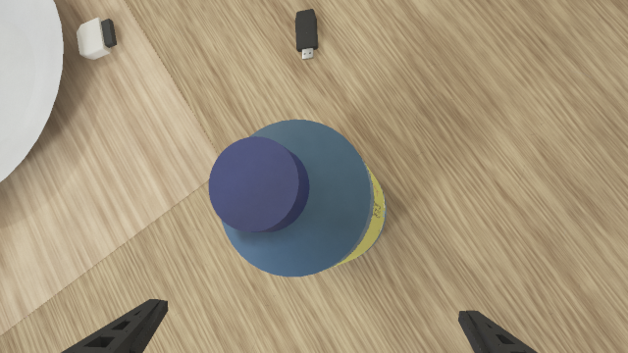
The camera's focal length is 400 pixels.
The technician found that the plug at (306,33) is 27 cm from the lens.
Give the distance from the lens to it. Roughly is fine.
27 cm
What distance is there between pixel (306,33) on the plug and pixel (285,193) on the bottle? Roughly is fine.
18 cm
